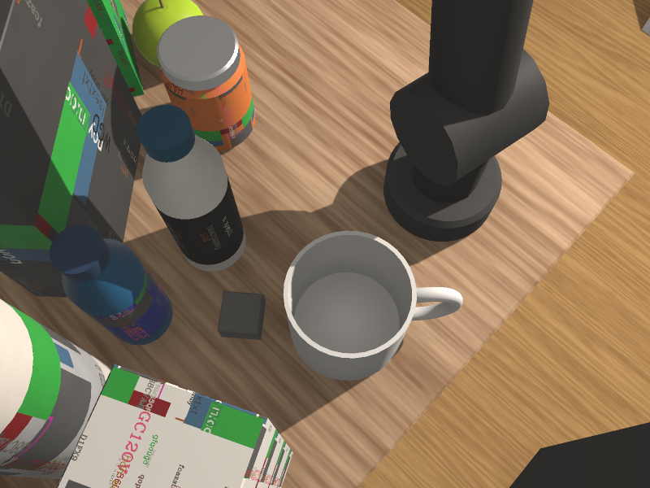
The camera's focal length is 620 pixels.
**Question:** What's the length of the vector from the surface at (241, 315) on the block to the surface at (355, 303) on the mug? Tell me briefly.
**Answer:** Approximately 87 mm.

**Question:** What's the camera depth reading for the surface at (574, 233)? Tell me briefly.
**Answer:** About 504 mm from the camera.

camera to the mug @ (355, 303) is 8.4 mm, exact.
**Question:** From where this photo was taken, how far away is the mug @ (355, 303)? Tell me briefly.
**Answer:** I think there's been a mix-up: it looks like 478 mm, not 8.4 mm.

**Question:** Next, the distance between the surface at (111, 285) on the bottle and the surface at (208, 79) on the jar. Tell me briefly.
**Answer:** It's about 164 mm.

